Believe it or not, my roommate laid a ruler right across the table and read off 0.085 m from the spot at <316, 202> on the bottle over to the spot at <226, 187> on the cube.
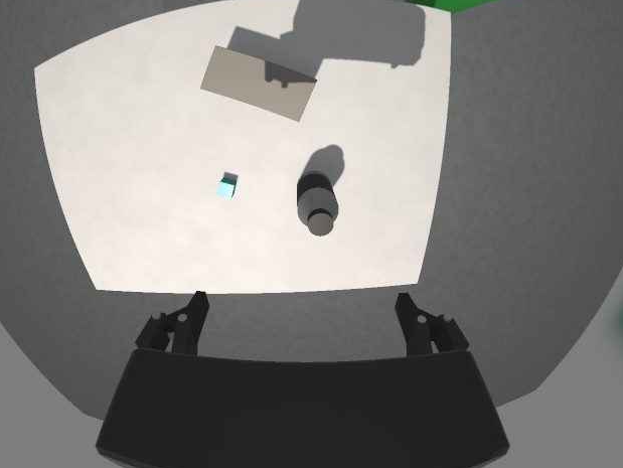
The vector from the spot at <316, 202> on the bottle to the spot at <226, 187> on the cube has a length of 0.085 m.
